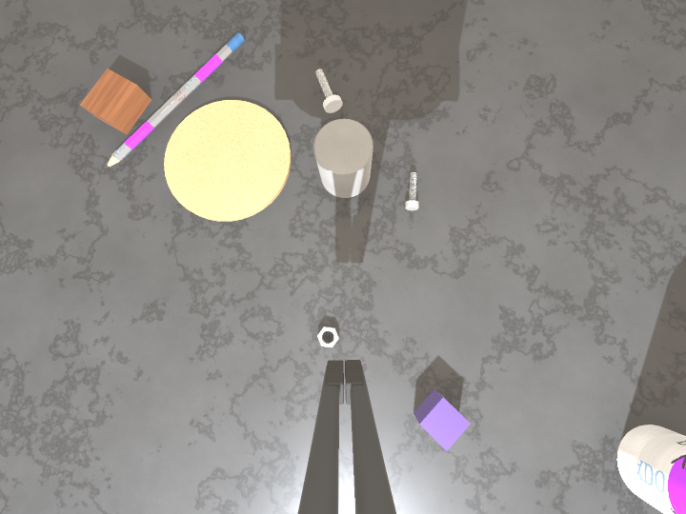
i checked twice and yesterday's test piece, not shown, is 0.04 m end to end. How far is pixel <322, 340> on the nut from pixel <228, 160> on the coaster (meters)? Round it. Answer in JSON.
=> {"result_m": 0.15}
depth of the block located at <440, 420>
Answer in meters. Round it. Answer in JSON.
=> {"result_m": 0.2}
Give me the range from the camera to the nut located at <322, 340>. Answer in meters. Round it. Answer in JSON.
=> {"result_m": 0.22}
